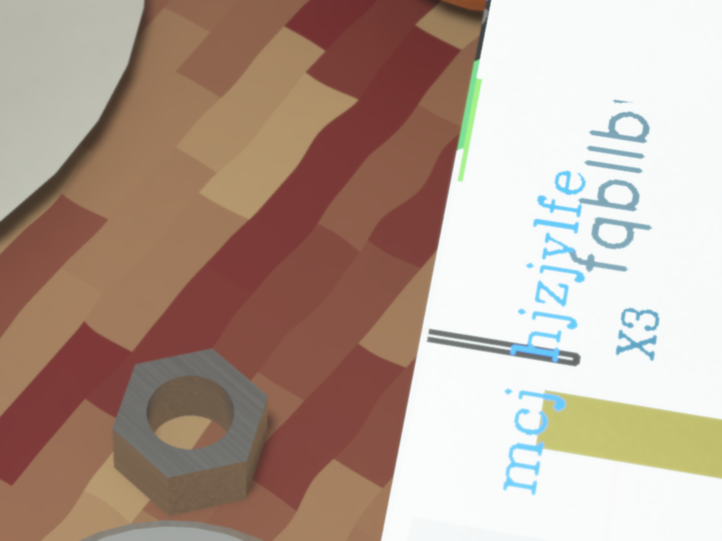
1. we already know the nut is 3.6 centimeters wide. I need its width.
3.6 centimeters.
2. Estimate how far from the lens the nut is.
Approximately 74.1 centimeters.
